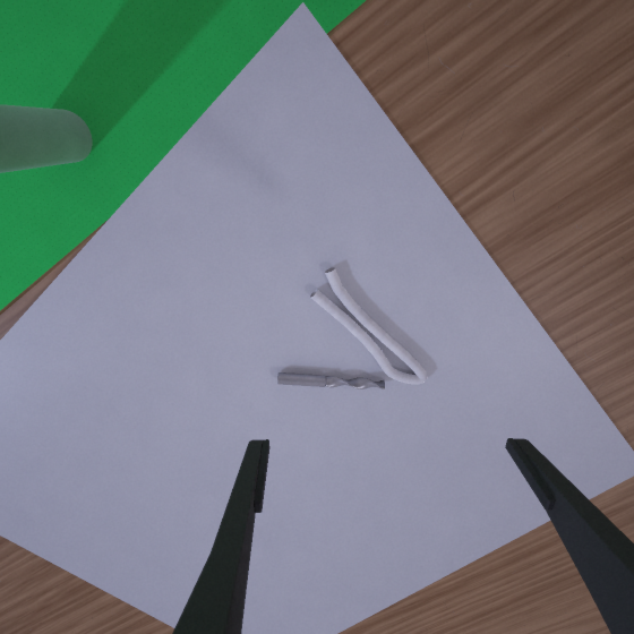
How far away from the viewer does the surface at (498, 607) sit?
Roughly 14.5 inches.

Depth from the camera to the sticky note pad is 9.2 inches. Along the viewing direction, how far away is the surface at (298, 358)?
9.9 inches or so.

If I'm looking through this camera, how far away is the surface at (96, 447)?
Its depth is about 10.9 inches.

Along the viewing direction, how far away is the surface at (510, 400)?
About 10.5 inches from the camera.

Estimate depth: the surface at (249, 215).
Approximately 8.4 inches.

